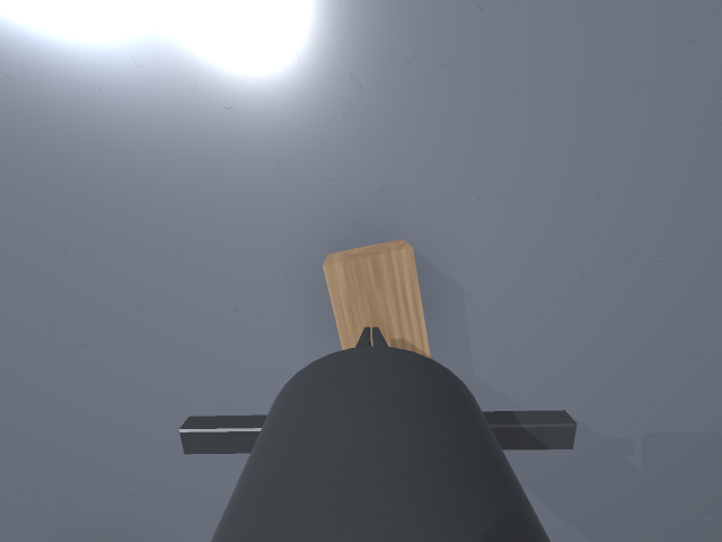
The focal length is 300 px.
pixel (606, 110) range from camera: 15.9 cm
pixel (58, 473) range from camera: 20.6 cm
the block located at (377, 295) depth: 14.8 cm
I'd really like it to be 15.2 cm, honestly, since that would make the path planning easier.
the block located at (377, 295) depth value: 14.8 cm
